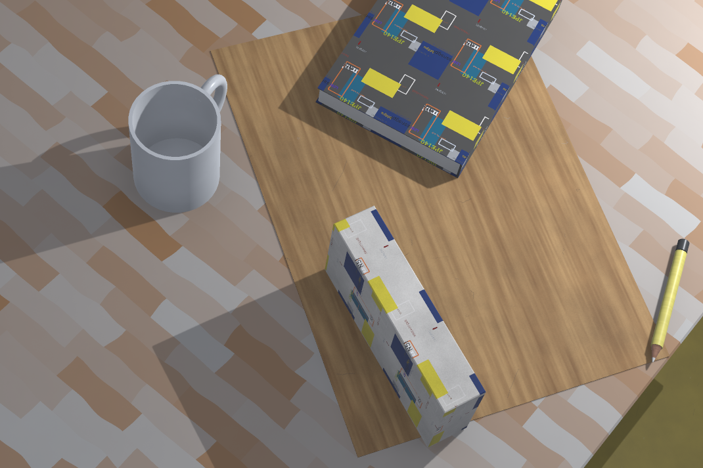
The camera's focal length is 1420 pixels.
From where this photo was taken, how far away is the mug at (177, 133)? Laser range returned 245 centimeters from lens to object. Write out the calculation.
Depth = 245.0 cm (your figure)
No estimate is needed, so the answer is 245.0 cm.
